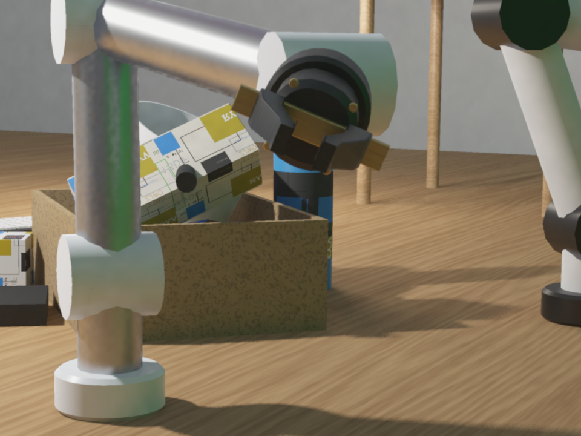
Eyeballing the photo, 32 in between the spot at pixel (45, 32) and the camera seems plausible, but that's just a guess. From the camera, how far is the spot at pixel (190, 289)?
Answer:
52.5 in
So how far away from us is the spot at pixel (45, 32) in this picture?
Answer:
187.4 in
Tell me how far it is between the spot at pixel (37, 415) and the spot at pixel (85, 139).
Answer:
9 in
